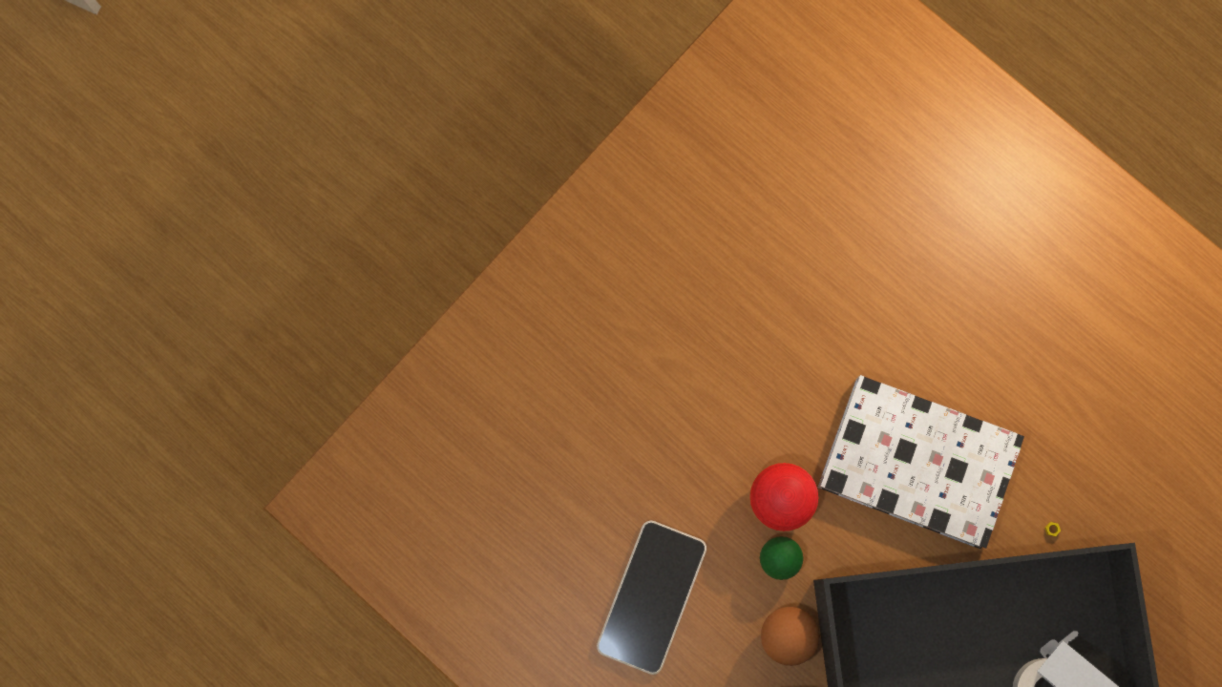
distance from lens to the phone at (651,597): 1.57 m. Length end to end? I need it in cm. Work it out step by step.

Distance from the camera = 157.0 cm (given)
Edge pixels: (626, 663), (677, 531)
Size in the image = sqrt((677 - 626)^2 + (663 - 531)^2) = 142 px
Focal length ≈ 1580 px
Physical size = distance from the camera * size in the image / focal length = 157.0 * 142 / 1580 = 14.1 cm
